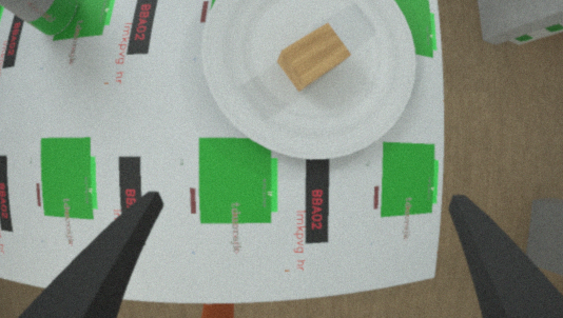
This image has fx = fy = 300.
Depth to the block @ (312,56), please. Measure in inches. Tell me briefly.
I'd say 9.7 in.
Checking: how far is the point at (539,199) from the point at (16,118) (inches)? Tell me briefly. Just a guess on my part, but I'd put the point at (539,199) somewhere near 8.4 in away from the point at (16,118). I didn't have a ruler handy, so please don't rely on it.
Roughly 84.9 in in a straight line.
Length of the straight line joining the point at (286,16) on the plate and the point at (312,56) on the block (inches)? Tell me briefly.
Just about 2.6 in.
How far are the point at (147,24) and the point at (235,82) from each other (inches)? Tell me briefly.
Approximately 4.6 in.
